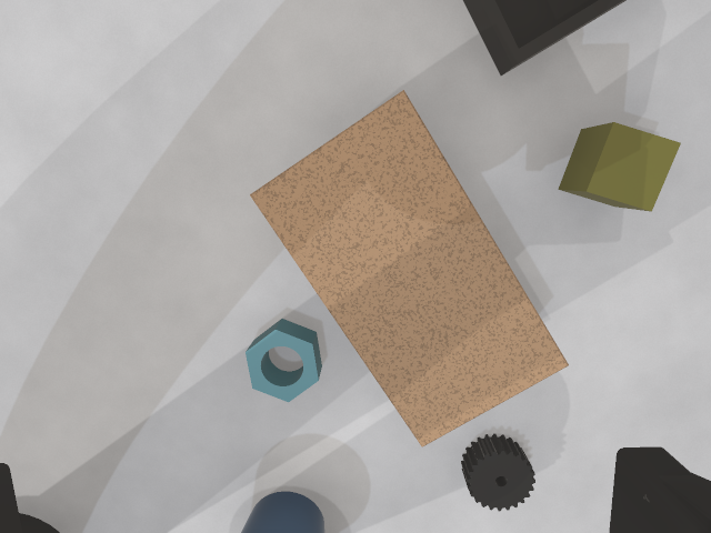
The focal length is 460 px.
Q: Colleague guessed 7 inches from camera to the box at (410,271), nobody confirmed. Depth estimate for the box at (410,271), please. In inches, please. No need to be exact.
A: 8 inches
